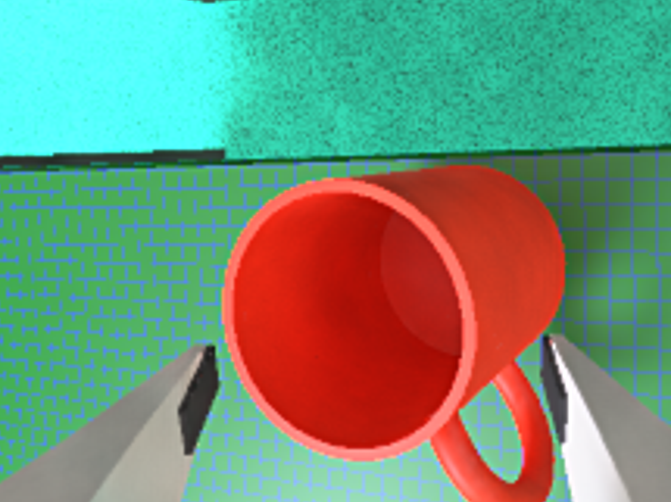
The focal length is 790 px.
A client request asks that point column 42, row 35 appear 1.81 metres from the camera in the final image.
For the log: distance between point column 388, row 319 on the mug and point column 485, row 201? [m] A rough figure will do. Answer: 0.08 metres
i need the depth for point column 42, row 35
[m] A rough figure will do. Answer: 1.38 metres
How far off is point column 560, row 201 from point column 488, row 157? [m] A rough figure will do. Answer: 0.03 metres
